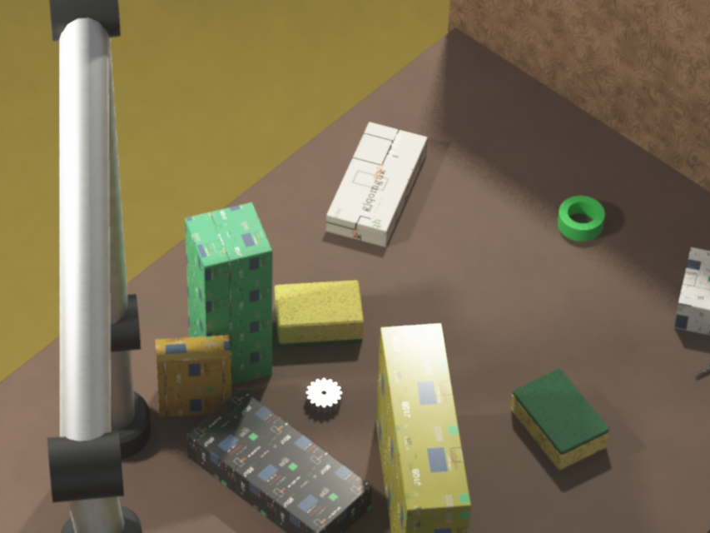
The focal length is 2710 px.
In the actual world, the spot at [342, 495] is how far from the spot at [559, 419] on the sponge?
approximately 0.25 meters
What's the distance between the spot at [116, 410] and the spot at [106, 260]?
approximately 0.43 meters
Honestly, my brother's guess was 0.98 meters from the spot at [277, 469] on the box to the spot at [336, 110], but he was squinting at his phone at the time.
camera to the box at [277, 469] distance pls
approximately 2.73 meters
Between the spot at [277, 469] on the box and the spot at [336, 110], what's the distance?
approximately 1.38 meters
